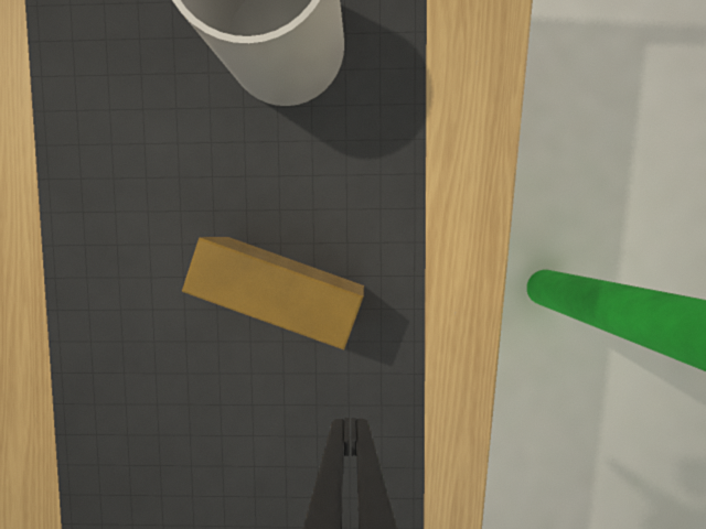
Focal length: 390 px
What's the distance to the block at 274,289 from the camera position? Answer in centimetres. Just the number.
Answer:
22.6
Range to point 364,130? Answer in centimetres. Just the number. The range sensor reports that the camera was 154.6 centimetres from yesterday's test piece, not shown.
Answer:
26.6
